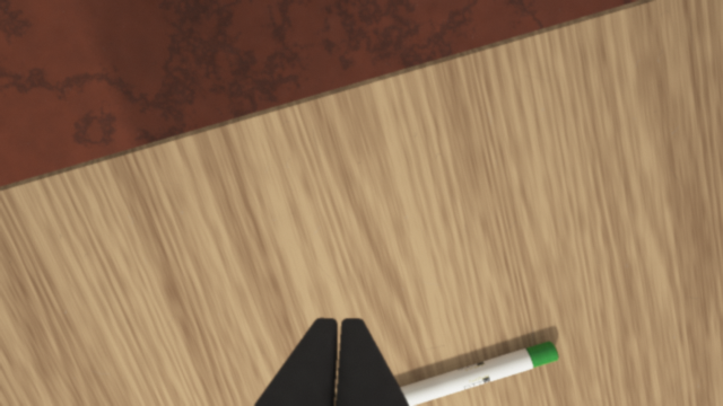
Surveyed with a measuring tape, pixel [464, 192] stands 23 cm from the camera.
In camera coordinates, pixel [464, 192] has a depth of 23 cm.
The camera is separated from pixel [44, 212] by 22.7 cm.
